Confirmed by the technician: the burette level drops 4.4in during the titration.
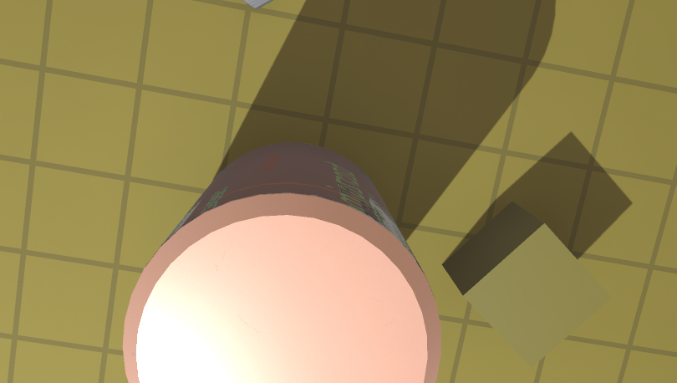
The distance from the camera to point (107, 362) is 10.5in.
